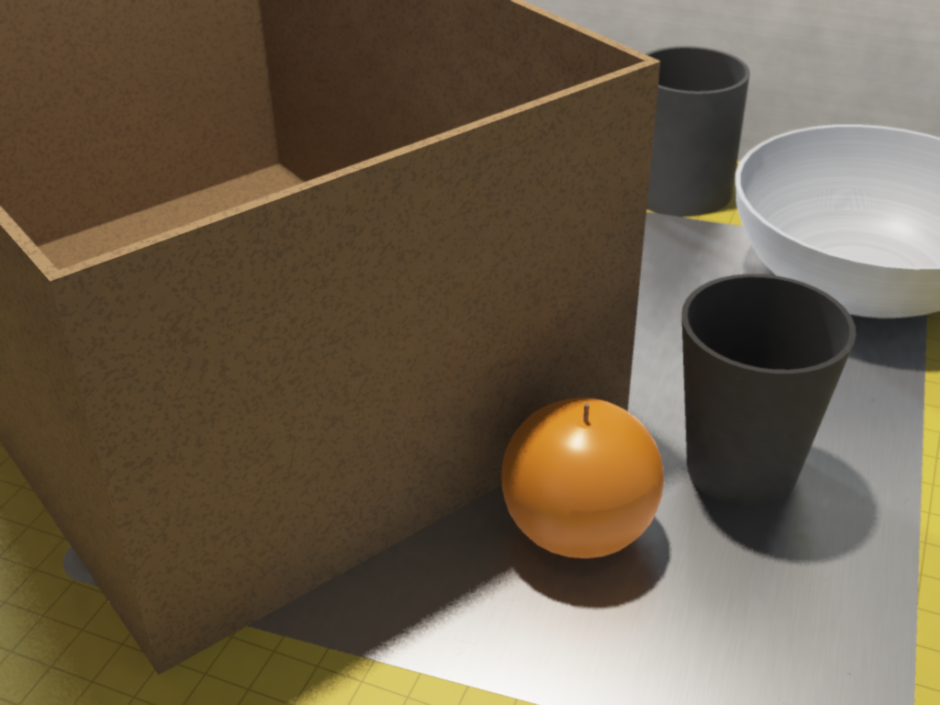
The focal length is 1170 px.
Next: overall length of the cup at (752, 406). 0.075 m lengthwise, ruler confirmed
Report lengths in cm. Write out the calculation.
Physical size ≈ 7.5 cm, as given
So the length is 7.5 cm.
